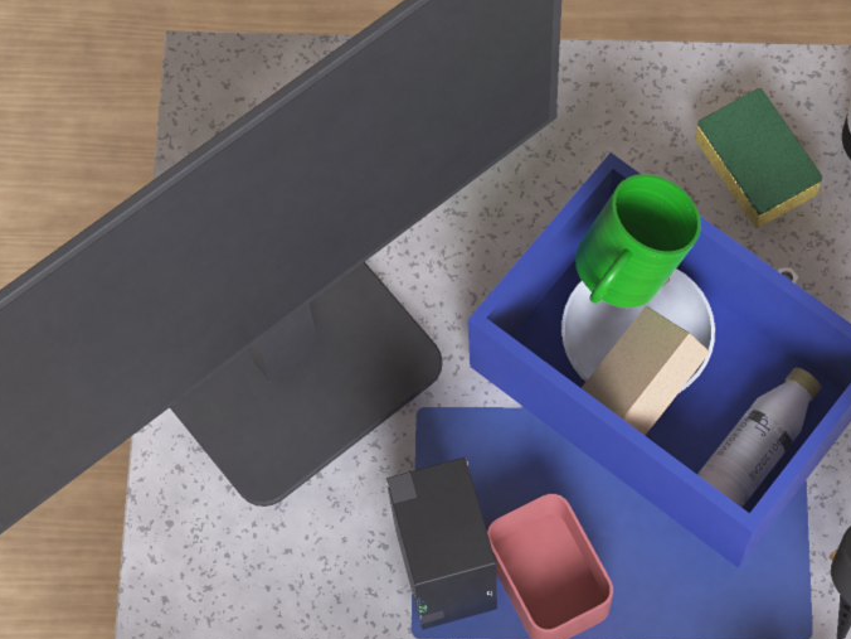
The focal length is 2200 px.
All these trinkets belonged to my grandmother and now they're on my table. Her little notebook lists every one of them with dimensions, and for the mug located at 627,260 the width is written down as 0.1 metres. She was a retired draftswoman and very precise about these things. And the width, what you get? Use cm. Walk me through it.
Physical size = 10.0 cm (your figure)
So the width is 10.0 cm.
